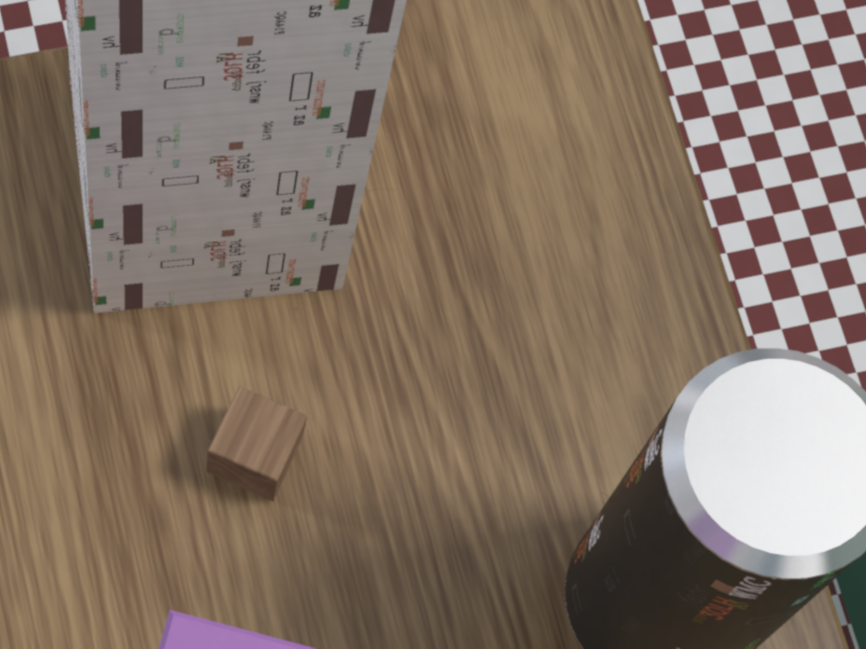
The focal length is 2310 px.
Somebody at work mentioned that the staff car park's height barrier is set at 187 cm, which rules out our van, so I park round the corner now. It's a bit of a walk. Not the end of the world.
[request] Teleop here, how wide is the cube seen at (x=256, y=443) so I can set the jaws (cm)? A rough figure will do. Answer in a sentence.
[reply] I'd put it at 2 cm.
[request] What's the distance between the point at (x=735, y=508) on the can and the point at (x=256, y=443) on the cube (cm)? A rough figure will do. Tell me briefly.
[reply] Looks like 16 cm.
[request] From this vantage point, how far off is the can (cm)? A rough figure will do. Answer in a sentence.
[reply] I'd estimate 50 cm.
